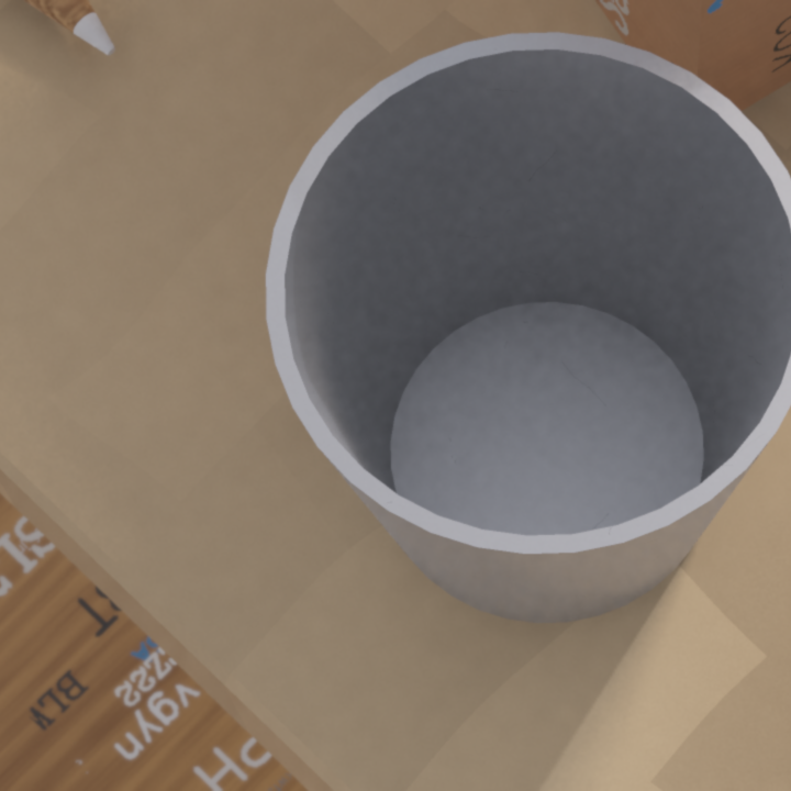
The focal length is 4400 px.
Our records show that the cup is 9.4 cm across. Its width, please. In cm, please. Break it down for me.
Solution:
True span = 9.4 cm, as given
So the width is 9.4 cm.
